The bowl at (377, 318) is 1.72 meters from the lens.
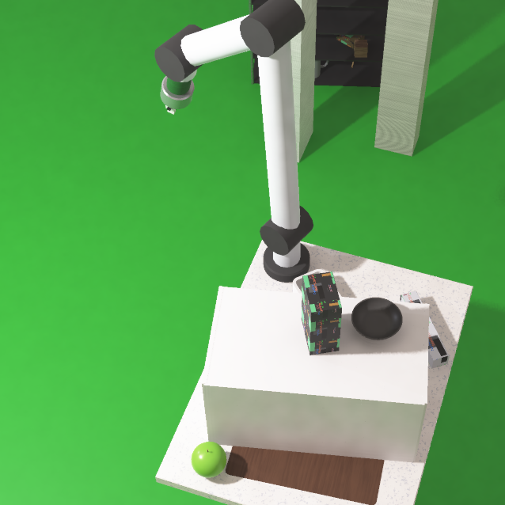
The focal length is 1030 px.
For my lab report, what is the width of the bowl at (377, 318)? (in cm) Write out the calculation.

Depth ≈ 172.0 cm (given)
Edge pixels: (359, 301), (393, 335)
Span in the image = √((393 − 359)² + (335 − 301)²) = 48 px
True span = depth × span in the image ÷ focal length = 172.0 × 48 ÷ 1030 = 8.0 cm
